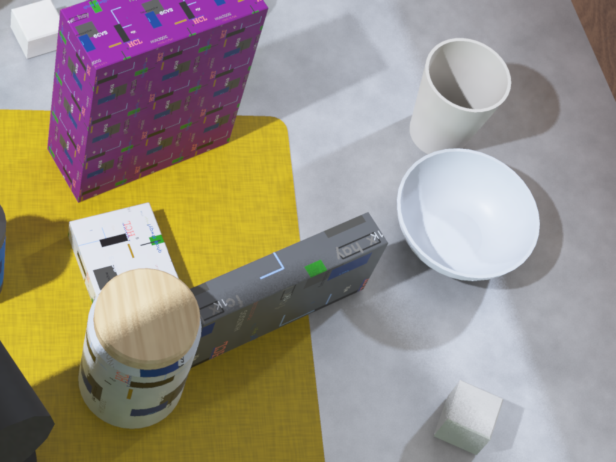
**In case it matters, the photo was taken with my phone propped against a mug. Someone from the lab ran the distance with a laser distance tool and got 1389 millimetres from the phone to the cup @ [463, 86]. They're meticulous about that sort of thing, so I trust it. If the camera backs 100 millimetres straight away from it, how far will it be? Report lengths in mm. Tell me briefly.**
It works out to 1489 millimetres.

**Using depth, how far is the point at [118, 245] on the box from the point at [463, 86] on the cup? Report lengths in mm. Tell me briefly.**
Straight line: 377 millimetres.

